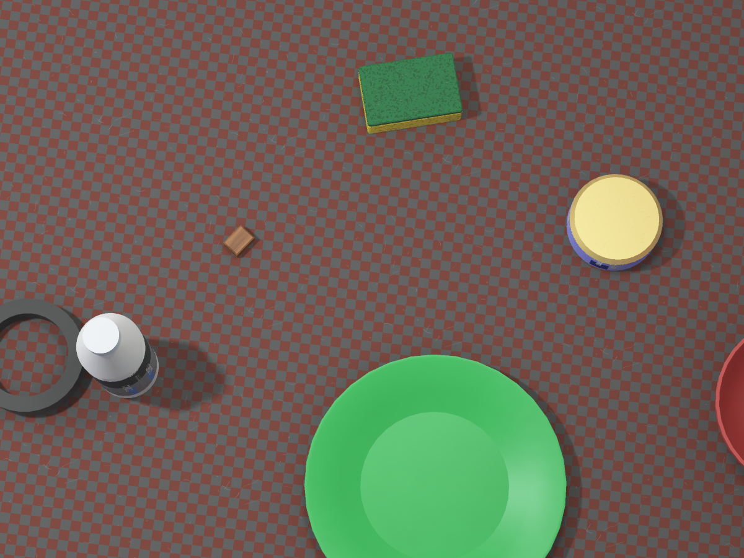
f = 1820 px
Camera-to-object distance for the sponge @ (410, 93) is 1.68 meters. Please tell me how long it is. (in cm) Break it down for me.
Distance from the camera ≈ 168.0 cm (your figure)
Opposite edges: (362, 100), (458, 85)
Span in pixels = √((458 - 362)² + (100 - 85)²) = 97 px
Real span = distance from the camera · span in pixels / focal length = 168.0 · 97 / 1820 = 9.0 cm
